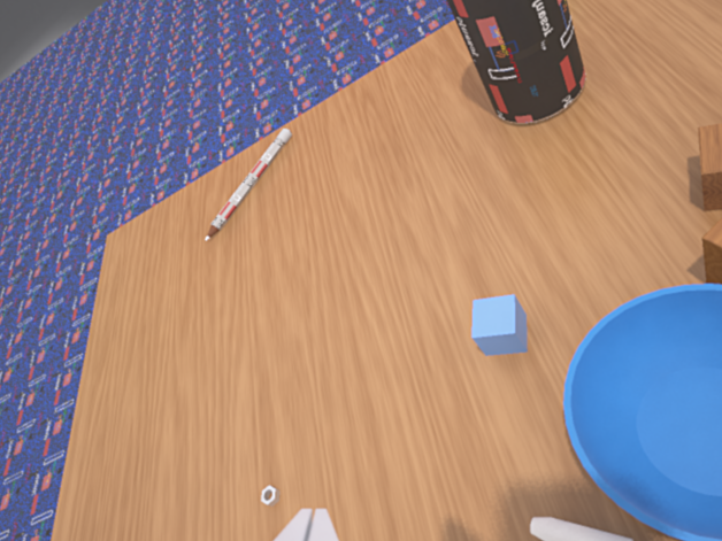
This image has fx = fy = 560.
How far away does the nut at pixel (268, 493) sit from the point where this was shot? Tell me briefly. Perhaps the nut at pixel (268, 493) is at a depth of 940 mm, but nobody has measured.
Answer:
Maybe 336 mm.
